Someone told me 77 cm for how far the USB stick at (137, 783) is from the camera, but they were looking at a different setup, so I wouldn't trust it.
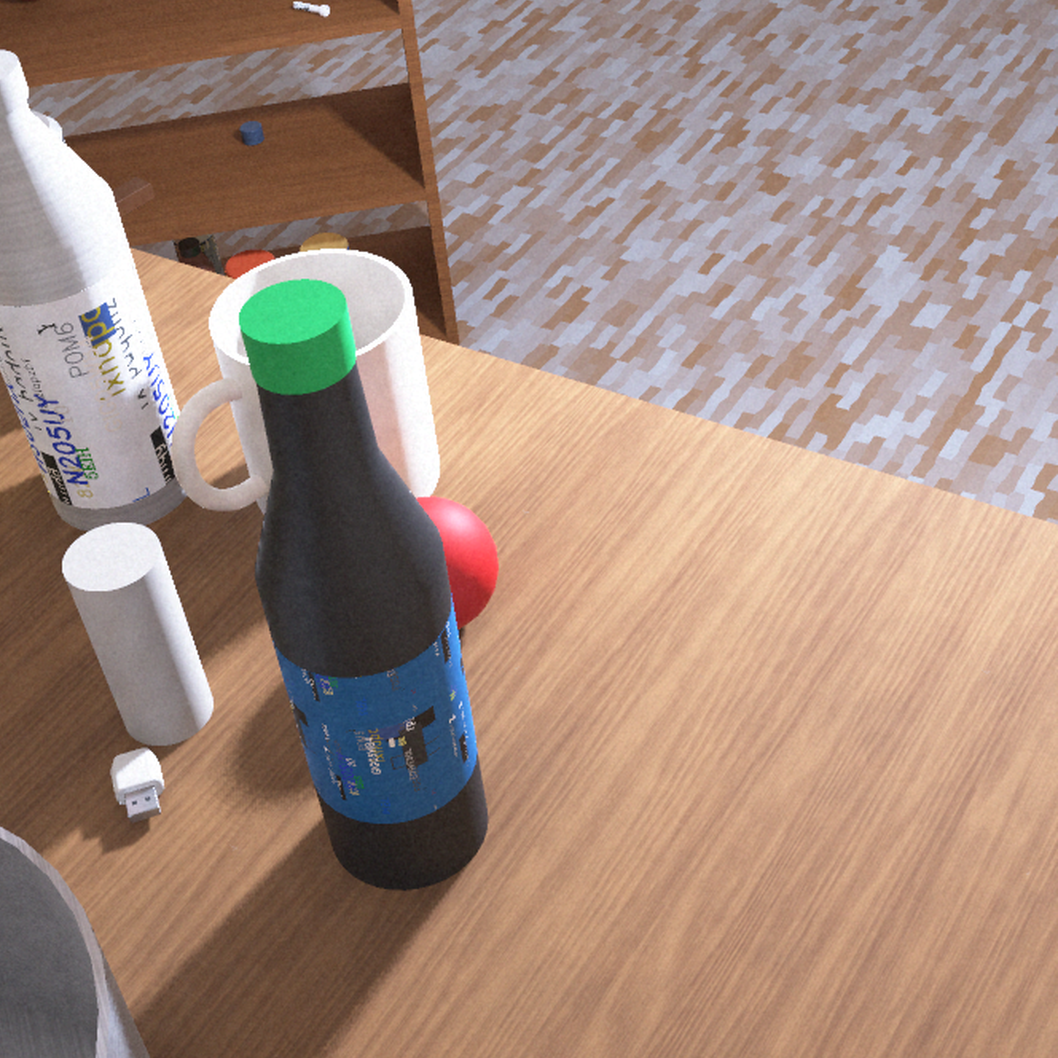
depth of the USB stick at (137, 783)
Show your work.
Physical size ≈ 1.8 cm
Edges: (115, 791), (161, 778)
Apparent size = √((161 − 115)² + (791 − 778)²) = 48 px
Focal length ≈ 1610 px
Distance = focal length × physical size ÷ apparent size = 1610 × 1.8 ÷ 48 = 60.4 cm
